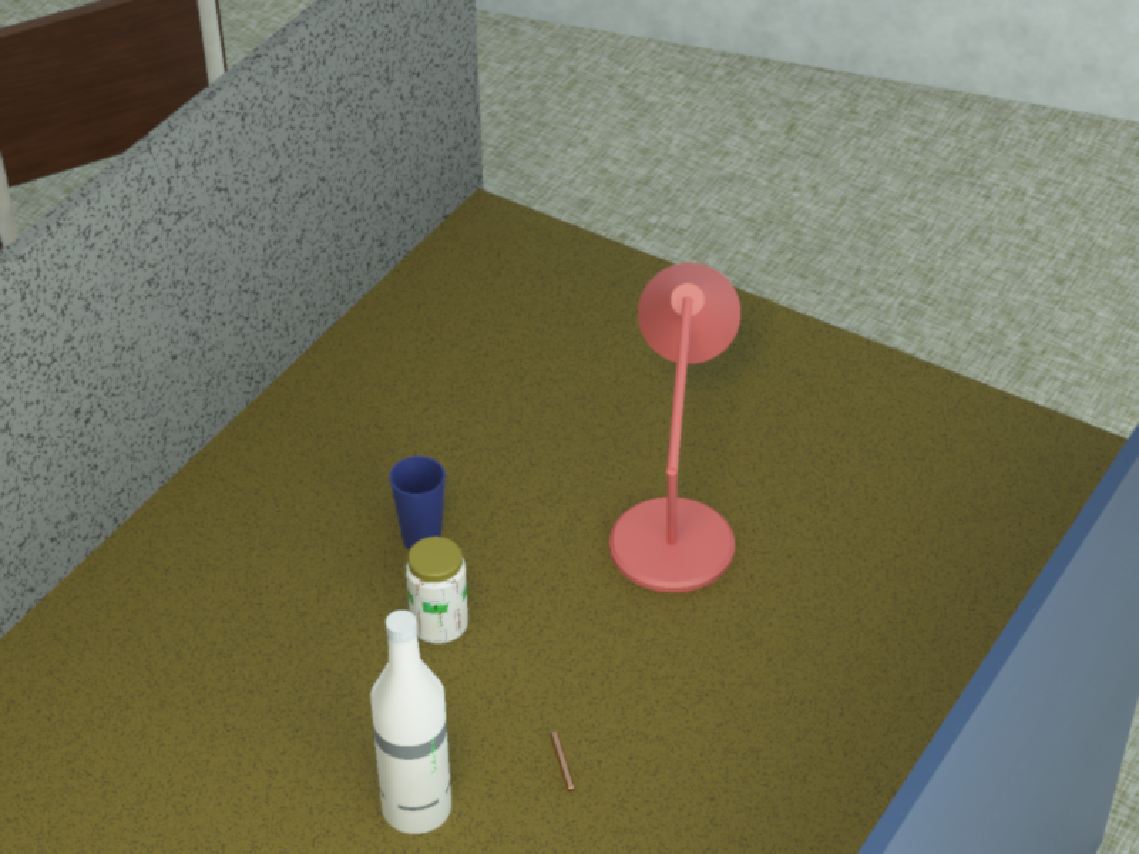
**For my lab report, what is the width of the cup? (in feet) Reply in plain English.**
Measured across, the cup comes to 0.2 ft.

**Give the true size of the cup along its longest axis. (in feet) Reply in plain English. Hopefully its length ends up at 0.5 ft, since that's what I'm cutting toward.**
The span of the cup along its longest direction is 0.3 ft.

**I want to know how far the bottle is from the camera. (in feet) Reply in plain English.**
The camera sees the bottle at a depth of 7.9 ft.

